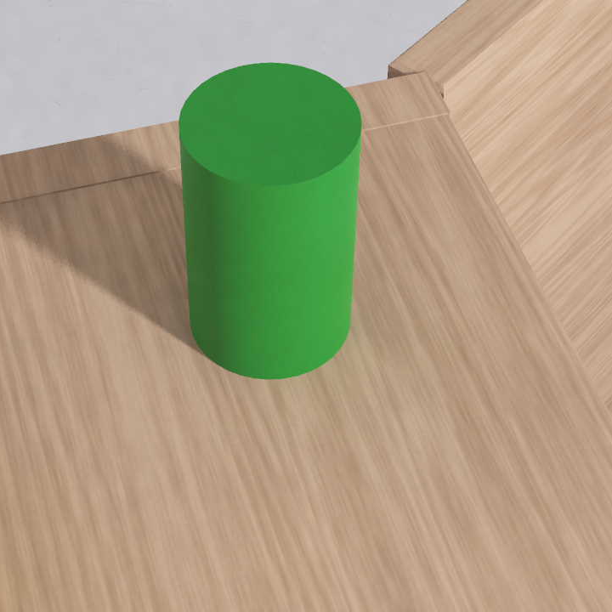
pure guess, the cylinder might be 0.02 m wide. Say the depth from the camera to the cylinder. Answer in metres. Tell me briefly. I'd say 0.248 m.
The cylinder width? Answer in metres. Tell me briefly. 0.027 m, roughly.
